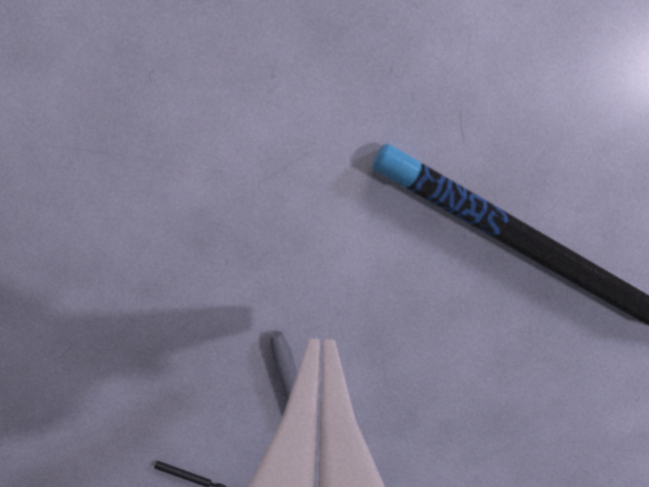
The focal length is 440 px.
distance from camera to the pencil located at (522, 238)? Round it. 15 centimetres
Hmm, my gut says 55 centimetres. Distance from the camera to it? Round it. 15 centimetres
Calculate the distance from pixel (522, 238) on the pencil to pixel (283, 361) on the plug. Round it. 10 centimetres
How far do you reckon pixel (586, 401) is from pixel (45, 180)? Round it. 23 centimetres
